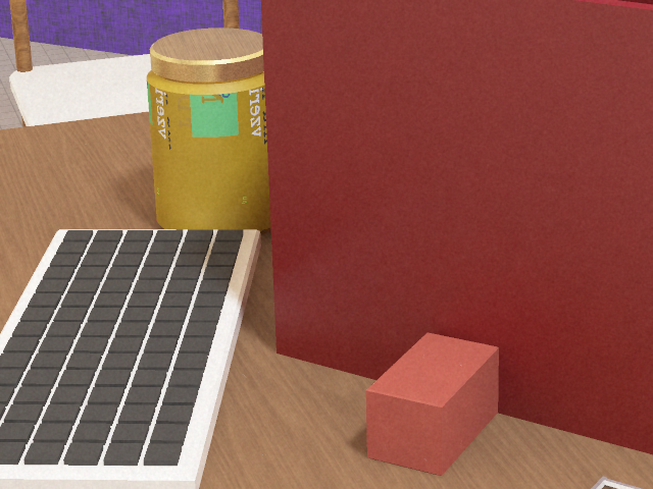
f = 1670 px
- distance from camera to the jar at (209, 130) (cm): 102.9
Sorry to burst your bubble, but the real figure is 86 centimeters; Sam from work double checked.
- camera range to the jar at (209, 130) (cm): 86
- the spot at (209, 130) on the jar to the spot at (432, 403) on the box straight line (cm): 26
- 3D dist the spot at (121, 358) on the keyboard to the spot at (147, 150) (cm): 31.3
